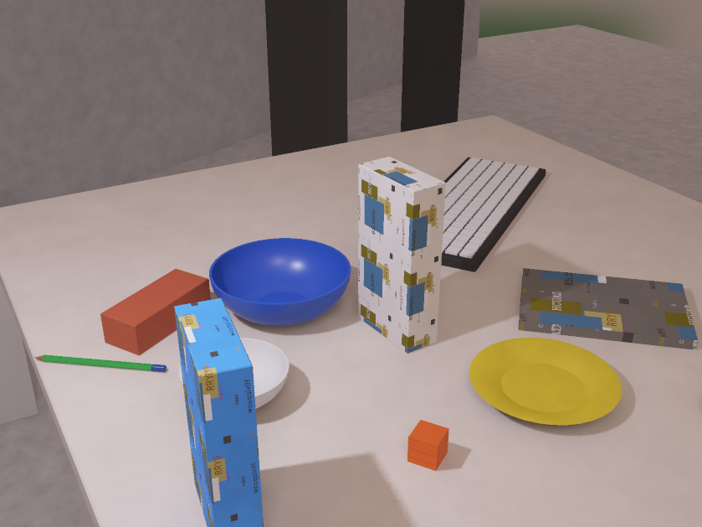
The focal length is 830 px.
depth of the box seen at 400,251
32.7 in
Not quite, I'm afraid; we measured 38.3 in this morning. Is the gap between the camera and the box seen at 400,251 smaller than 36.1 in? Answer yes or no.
No
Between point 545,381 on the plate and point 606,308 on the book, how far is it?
7.3 in
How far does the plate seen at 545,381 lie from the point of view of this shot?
37.8 in
